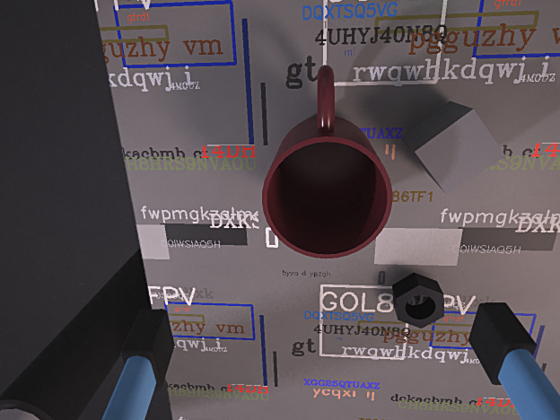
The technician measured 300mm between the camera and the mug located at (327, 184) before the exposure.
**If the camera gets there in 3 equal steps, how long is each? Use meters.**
0.1 metres

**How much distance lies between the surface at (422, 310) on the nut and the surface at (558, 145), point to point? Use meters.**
0.165 metres

